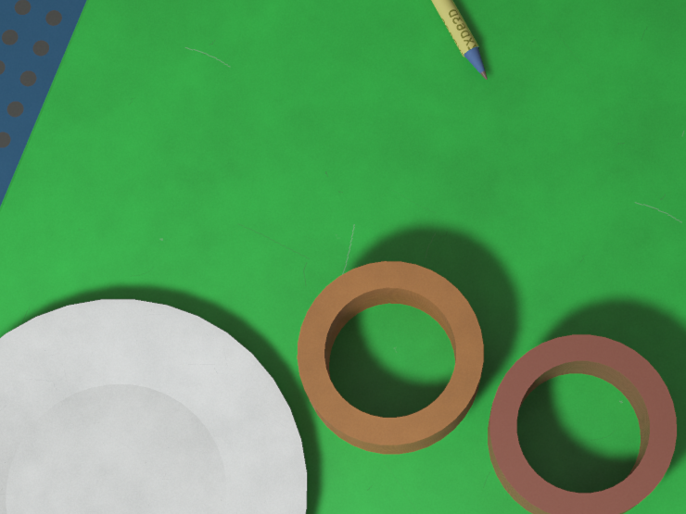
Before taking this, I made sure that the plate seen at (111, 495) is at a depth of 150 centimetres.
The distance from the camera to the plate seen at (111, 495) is 150 centimetres.
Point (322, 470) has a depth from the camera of 150.1 centimetres.
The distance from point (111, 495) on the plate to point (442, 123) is 41.8 centimetres.
